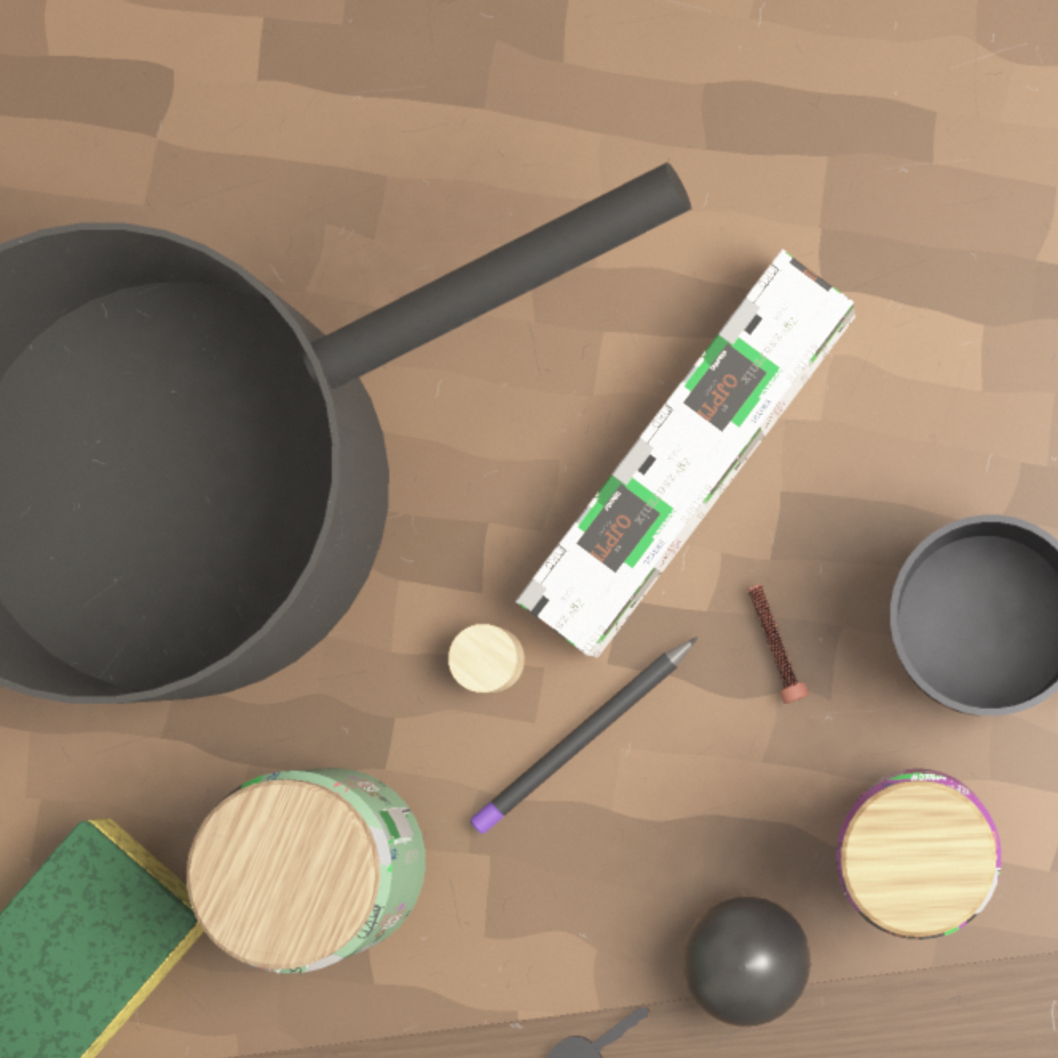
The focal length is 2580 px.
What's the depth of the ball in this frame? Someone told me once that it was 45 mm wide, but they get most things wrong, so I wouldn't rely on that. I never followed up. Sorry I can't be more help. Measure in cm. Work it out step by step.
True size ≈ 5.5 cm
Edge pixels: (682, 962), (809, 962)
Size in pixels = 809 - 682 = 127 px
Depth = focal length * true size / size in pixels = 2580 * 5.5 / 127 = 111.7 cm
